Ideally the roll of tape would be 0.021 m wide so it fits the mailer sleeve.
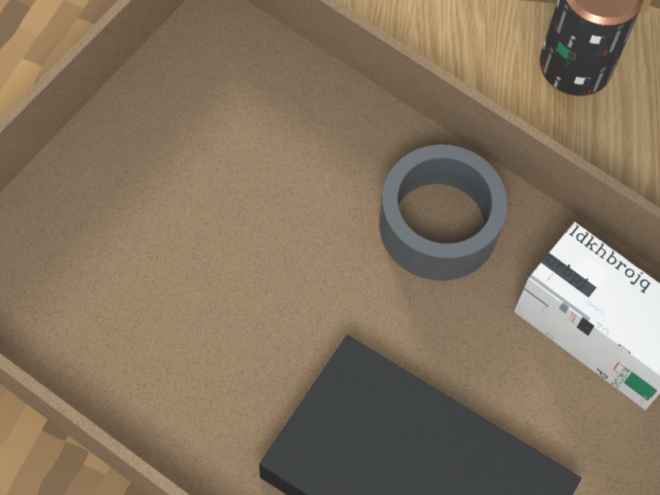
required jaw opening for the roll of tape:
0.098 m
